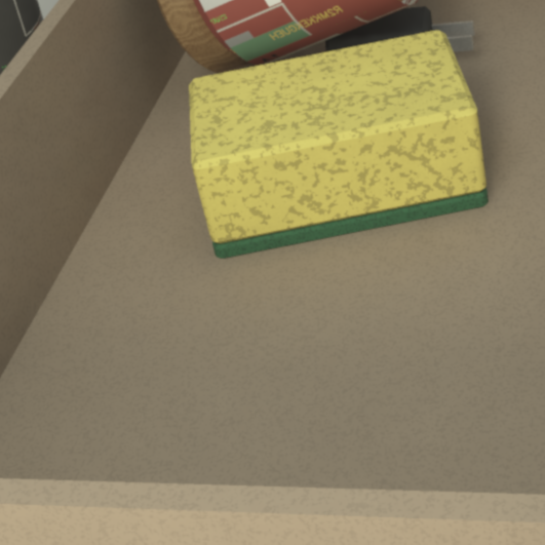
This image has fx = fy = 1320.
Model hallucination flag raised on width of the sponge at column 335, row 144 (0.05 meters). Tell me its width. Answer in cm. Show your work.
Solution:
Depth: about 43.7 cm
Opposite edges: (193, 171), (478, 115)
Apparent size = sqrt((478 - 193)^2 + (171 - 115)^2) = 290 px
Real size = depth * apparent size / focal length = 43.7 * 290 / 1320 = 9.6 cm
